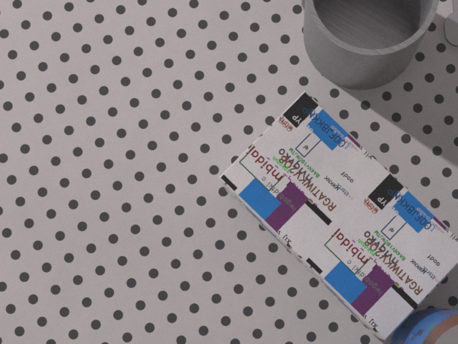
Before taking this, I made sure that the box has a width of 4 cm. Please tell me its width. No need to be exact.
4 cm
